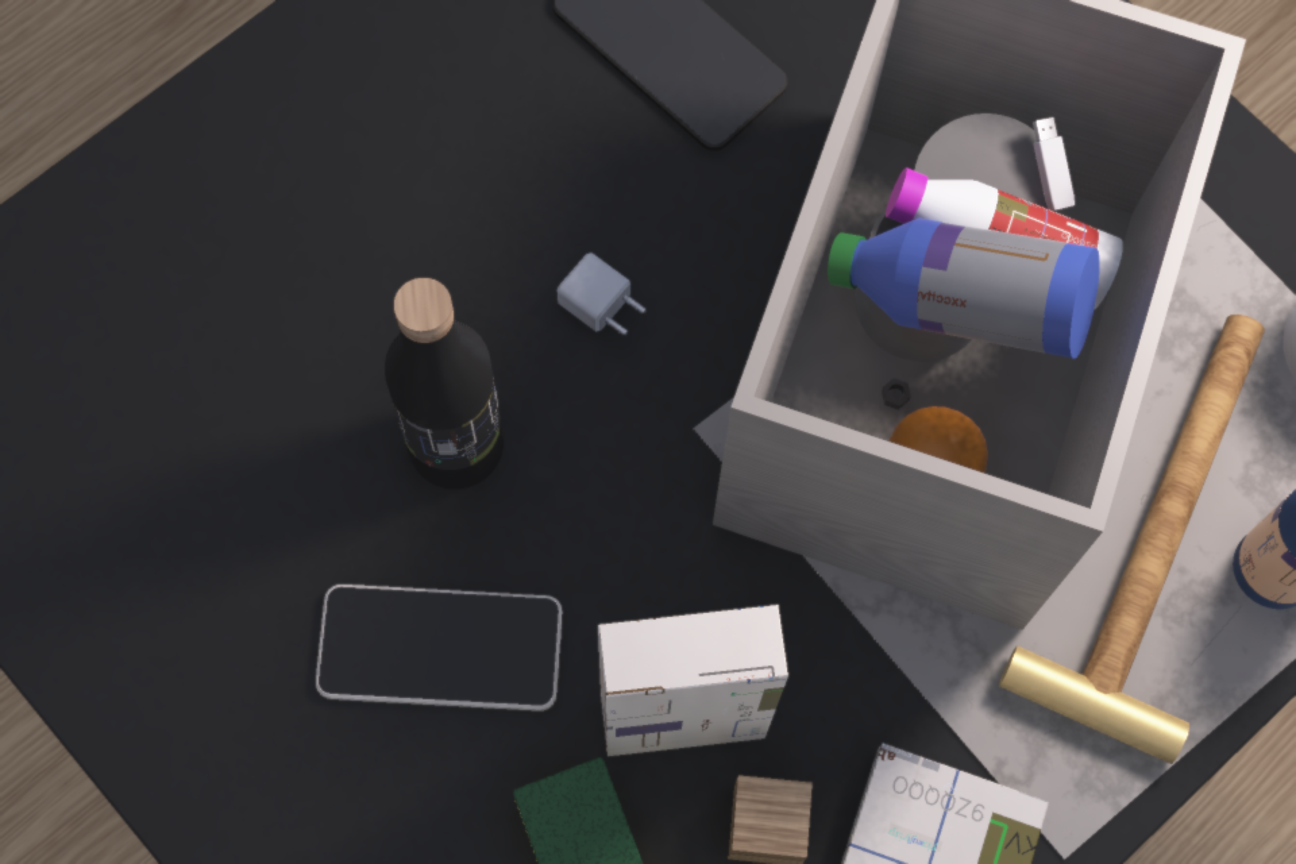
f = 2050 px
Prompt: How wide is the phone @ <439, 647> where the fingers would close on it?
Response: about 6.9 cm

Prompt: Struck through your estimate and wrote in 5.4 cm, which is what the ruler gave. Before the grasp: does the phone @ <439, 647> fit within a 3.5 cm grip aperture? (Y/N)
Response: N

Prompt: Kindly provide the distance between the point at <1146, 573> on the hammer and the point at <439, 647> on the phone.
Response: about 33.6 cm

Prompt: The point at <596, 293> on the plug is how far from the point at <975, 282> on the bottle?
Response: about 22.1 cm

